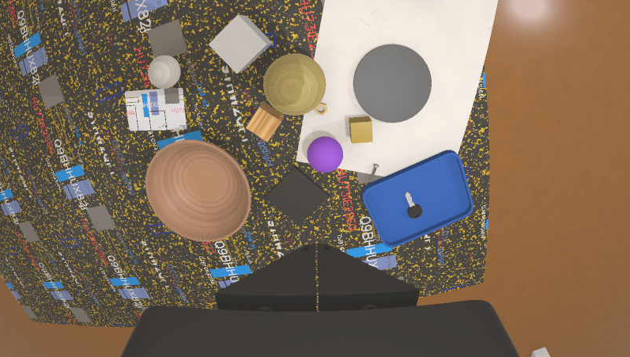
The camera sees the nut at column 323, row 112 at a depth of 16in.
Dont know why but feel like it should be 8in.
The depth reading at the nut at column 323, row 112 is 16in.
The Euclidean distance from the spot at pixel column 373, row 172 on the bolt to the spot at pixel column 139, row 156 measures 12in.
